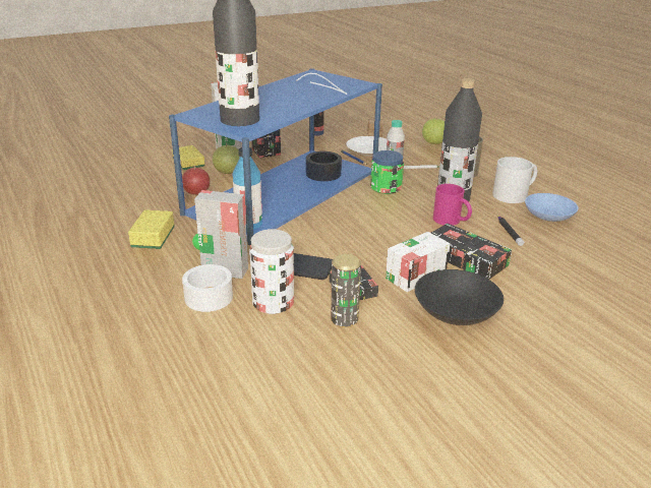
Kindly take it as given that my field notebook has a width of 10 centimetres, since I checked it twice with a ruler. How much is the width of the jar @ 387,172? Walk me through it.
Depth ≈ 166.9 cm
Opposite edges: (372, 171), (402, 173)
Span in the image = sqrt((402 - 372)^2 + (173 - 171)^2) = 30 px
Focal length ≈ 640 px
Actual span = depth * span in the image / focal length = 166.9 * 30 / 640 = 7.8 cm
